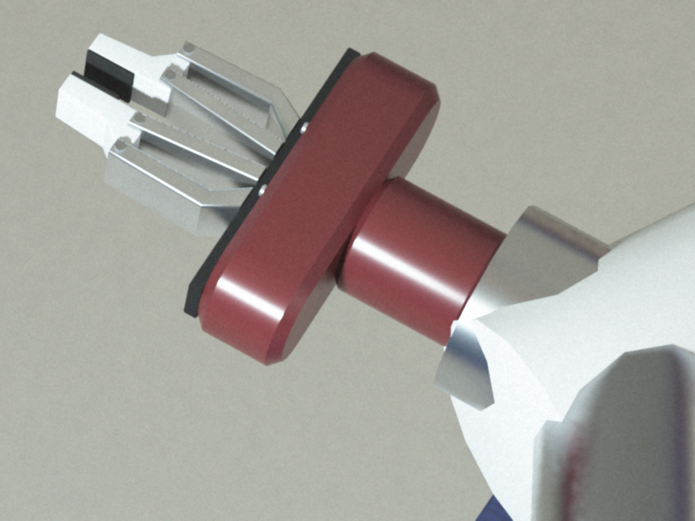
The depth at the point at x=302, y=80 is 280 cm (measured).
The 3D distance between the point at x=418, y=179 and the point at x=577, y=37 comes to 17 cm.
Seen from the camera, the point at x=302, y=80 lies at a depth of 280 cm.
